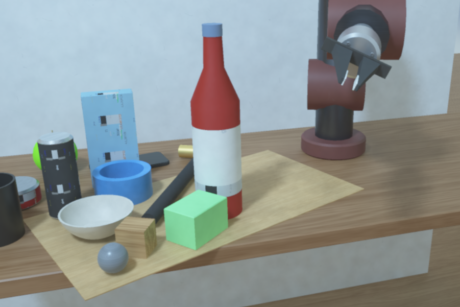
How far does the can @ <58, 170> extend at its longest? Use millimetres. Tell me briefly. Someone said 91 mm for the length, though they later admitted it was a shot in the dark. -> My estimate is 116 mm.
